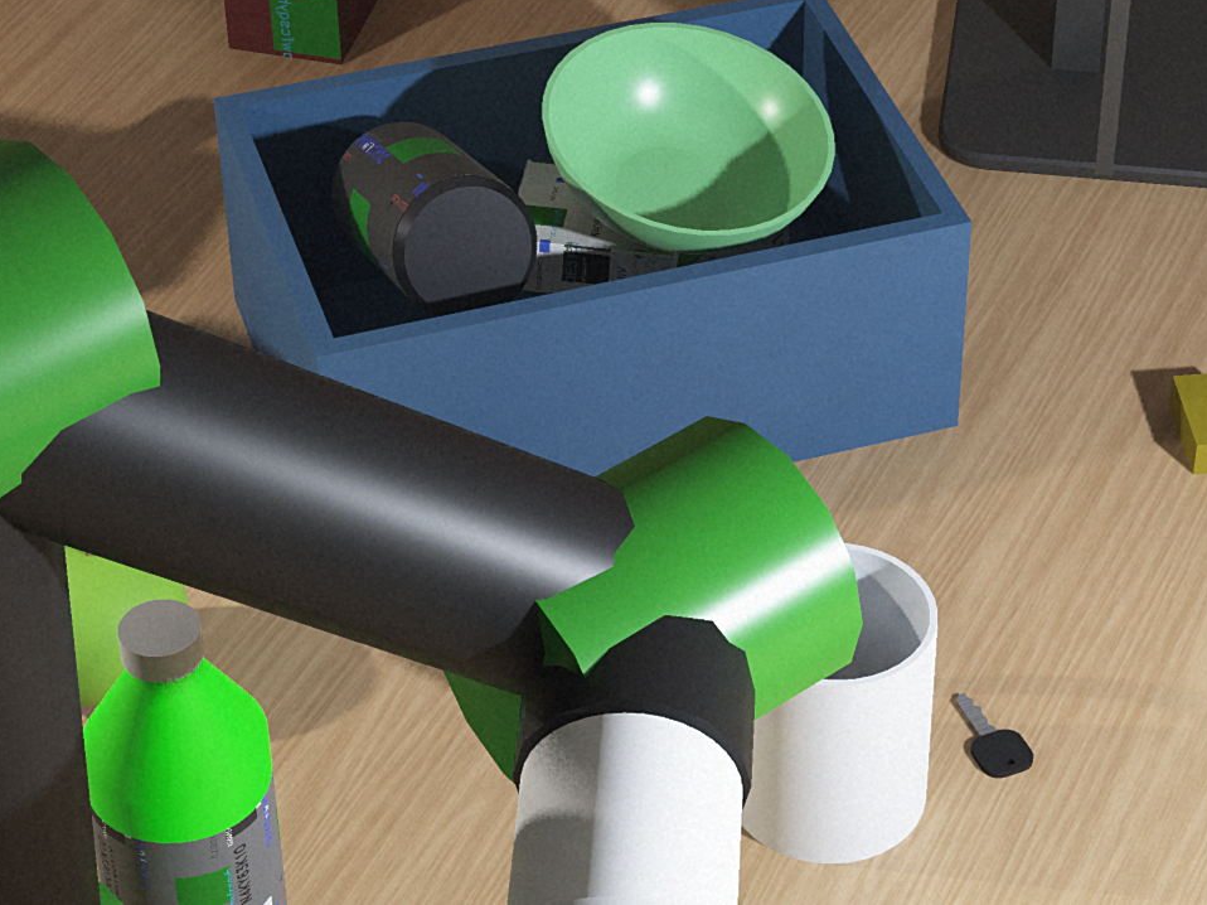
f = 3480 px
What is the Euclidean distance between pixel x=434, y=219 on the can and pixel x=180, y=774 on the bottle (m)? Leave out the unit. 0.34
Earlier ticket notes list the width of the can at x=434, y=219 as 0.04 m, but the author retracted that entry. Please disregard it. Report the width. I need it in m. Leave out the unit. 0.06
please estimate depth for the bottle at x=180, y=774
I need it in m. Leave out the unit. 1.26
